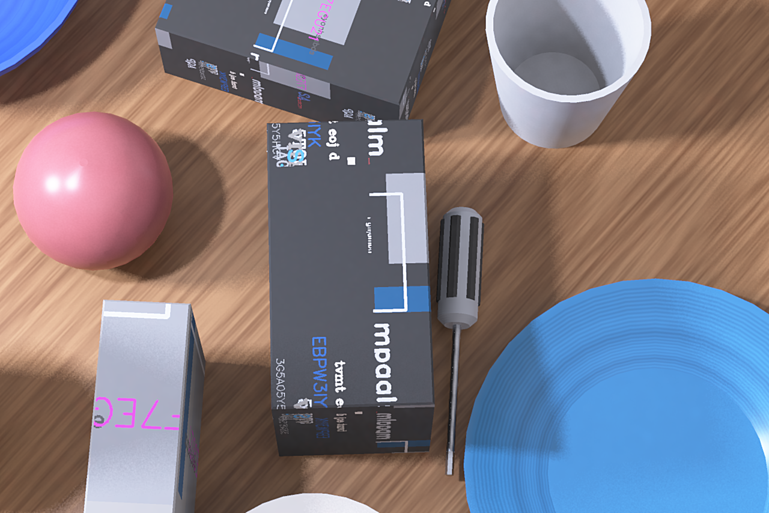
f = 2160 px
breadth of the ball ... 0.066 metres
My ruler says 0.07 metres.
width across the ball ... 0.07 metres
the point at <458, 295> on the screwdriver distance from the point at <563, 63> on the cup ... 0.132 metres
